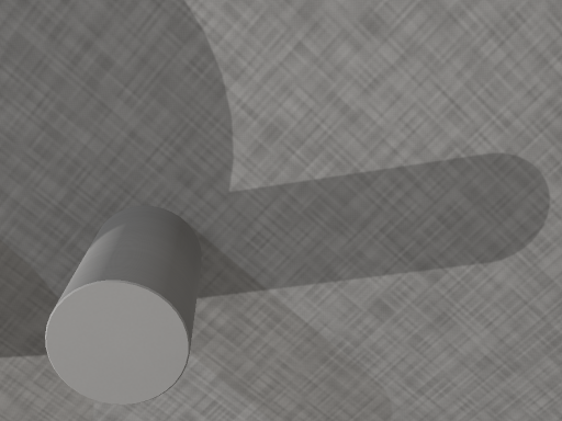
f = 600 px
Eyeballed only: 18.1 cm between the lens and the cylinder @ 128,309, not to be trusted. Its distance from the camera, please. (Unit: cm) Maybe 16.4 cm.
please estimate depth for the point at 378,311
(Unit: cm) Around 24 cm.
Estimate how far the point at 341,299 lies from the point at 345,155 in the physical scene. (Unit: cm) Roughly 5.8 cm in a straight line.
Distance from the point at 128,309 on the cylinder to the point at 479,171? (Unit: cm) Approximately 13.4 cm.
